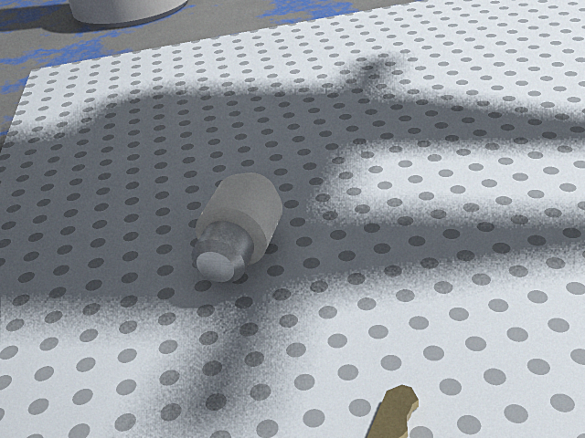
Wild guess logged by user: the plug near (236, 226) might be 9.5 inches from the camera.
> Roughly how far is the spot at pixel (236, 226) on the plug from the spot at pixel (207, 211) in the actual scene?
0.4 inches
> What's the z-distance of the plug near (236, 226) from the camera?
7.6 inches
